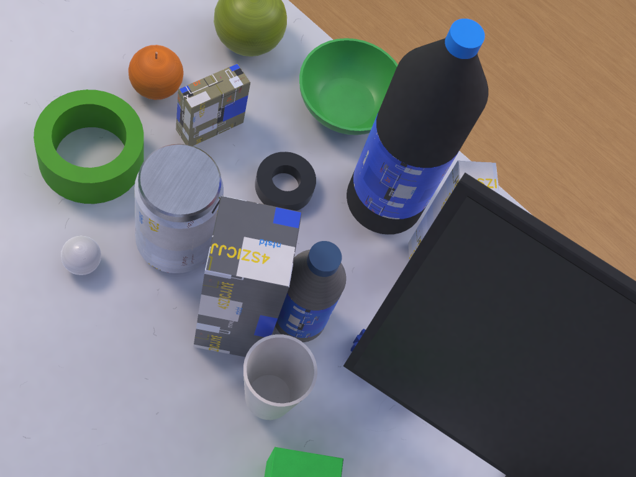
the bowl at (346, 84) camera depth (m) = 1.151
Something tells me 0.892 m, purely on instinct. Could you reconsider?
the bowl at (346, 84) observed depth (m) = 1.151
